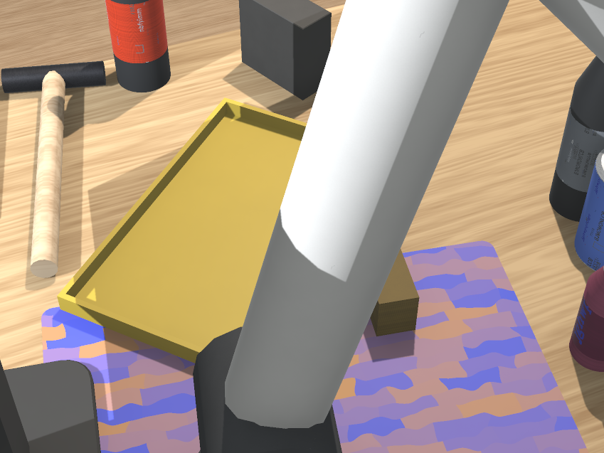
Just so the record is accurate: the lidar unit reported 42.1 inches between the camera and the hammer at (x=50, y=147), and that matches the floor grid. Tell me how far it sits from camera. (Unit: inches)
42.1

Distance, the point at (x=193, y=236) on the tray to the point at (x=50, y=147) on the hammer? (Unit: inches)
7.3

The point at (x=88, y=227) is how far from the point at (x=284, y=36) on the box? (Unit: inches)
11.6

